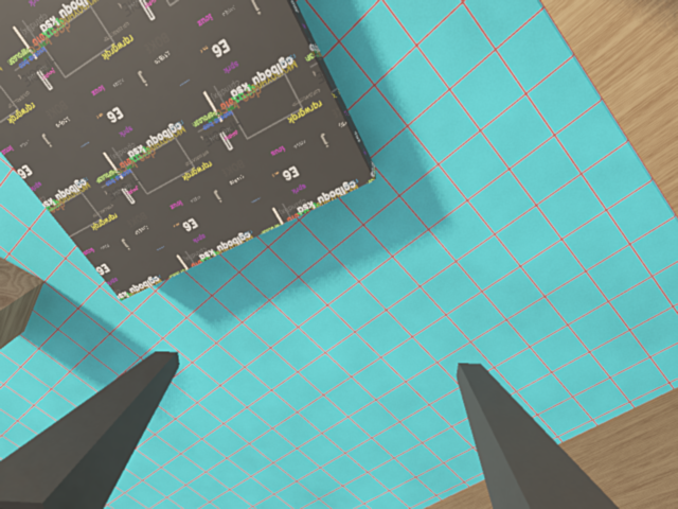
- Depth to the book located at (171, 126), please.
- ~19.5 centimeters
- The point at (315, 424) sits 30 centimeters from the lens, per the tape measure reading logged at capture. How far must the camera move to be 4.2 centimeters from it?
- 25.8 centimeters
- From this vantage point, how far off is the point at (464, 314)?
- ~25.3 centimeters
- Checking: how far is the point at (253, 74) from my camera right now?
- ~18.3 centimeters
